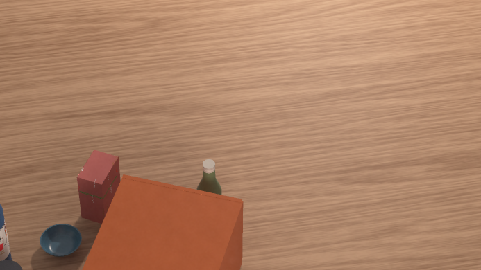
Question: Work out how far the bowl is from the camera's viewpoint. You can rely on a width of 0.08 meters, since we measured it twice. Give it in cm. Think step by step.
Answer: Physical size ≈ 8.0 cm (from the question)
Edge pixels: (40, 240), (81, 240)
Apparent size = 81 - 40 = 41 px
Focal length ≈ 1420 px
Depth = focal length × physical size / apparent size = 1420 × 8.0 / 41 = 277.1 cm
